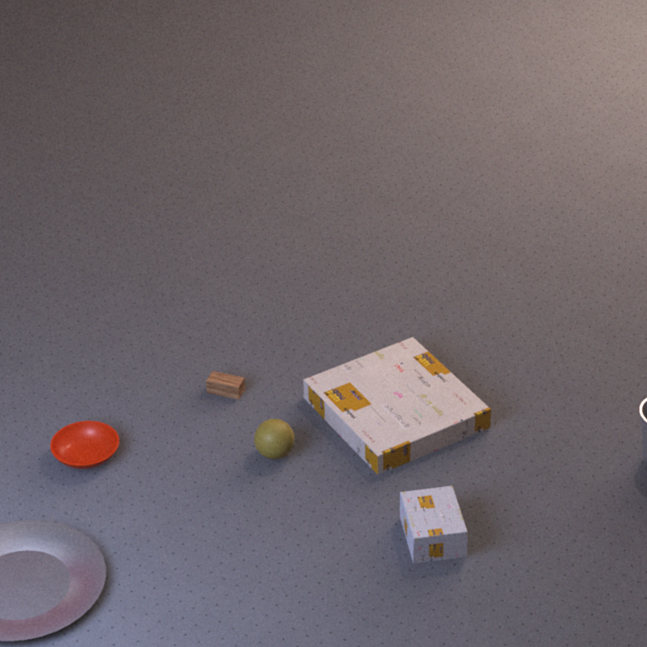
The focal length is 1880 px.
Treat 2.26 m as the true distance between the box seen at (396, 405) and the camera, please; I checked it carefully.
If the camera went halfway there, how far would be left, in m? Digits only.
1.13
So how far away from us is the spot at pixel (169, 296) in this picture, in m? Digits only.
2.5
